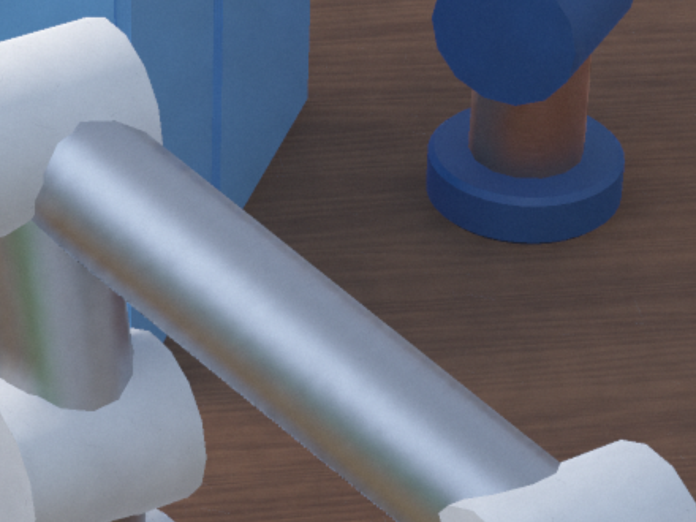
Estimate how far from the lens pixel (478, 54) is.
2.23 m.
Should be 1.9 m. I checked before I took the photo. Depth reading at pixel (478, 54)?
1.9 m.
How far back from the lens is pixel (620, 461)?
1.49 m.
